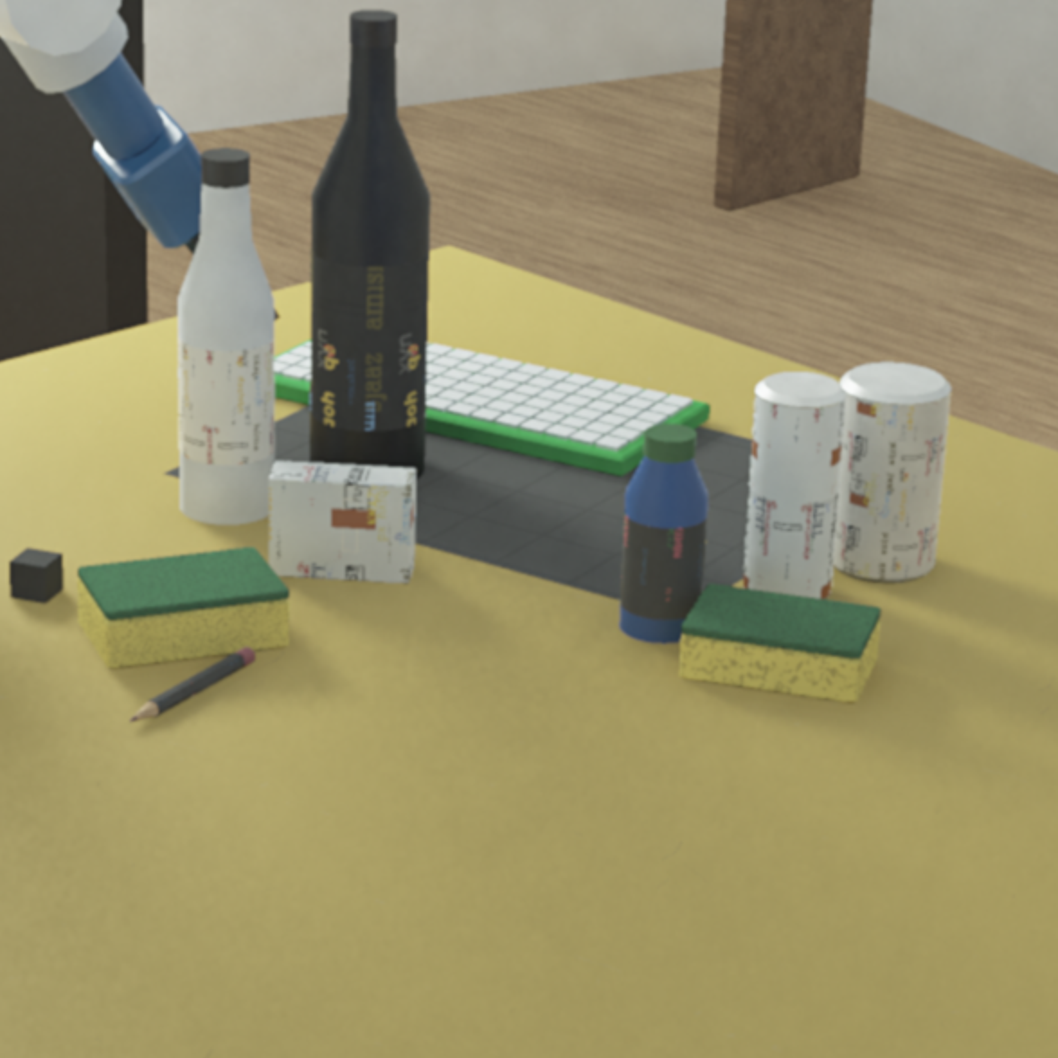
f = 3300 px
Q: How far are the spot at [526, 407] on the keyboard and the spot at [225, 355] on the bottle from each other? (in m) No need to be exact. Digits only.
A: 0.3
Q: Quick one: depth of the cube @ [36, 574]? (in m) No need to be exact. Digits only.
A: 2
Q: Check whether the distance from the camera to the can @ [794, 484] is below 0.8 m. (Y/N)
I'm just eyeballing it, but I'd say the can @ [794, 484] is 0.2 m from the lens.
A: N.
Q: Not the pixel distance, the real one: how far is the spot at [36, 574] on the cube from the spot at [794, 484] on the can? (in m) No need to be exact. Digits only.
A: 0.5
